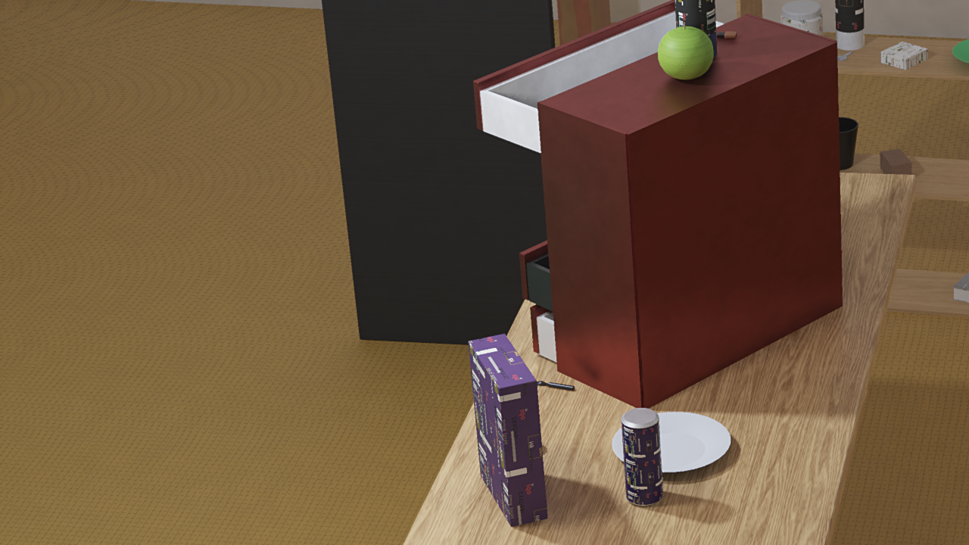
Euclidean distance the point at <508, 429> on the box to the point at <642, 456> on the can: 20 cm
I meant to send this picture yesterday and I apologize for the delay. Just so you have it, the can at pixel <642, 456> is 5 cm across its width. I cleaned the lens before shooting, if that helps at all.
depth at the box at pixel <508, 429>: 353 cm
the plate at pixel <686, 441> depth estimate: 375 cm
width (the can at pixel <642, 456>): 5 cm
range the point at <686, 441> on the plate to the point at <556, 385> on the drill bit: 26 cm
